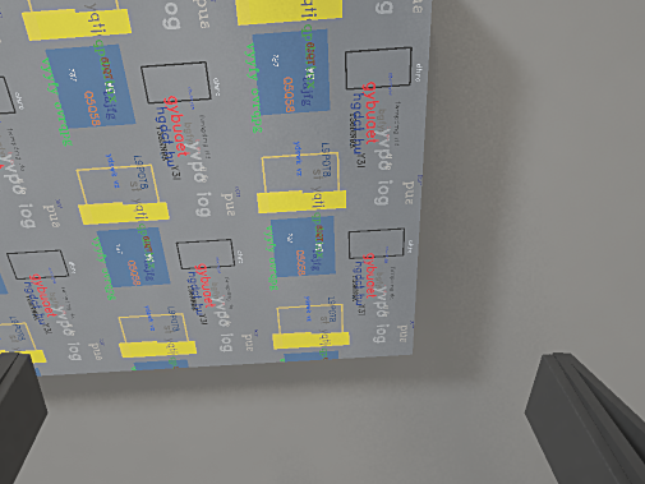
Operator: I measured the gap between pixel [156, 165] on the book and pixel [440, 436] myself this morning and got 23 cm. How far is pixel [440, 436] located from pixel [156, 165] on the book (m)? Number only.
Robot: 0.23
